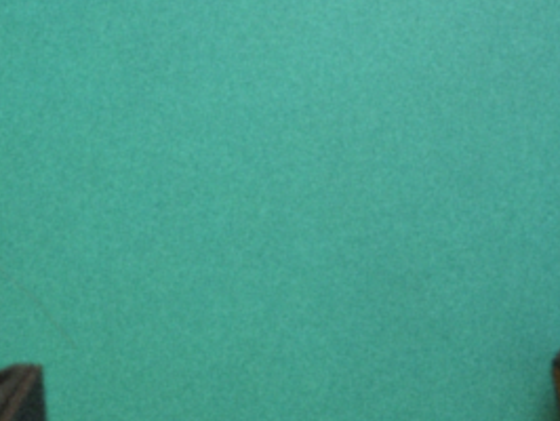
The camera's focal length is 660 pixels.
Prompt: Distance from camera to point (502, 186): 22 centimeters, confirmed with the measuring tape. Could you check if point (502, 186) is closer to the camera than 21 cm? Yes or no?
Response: no

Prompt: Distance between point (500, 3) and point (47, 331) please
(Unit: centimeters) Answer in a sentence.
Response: It comes to 19.3 cm.

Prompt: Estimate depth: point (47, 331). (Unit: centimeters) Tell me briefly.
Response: 22.3 cm.

